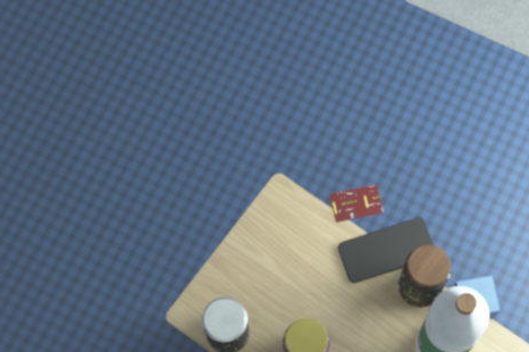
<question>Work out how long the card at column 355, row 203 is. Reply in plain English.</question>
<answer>Around 0.08 metres, longest side.</answer>
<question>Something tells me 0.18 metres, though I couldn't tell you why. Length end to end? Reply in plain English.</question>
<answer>It comes to about 0.08 metres.</answer>
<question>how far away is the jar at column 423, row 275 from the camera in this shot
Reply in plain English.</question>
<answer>About 1.96 metres.</answer>
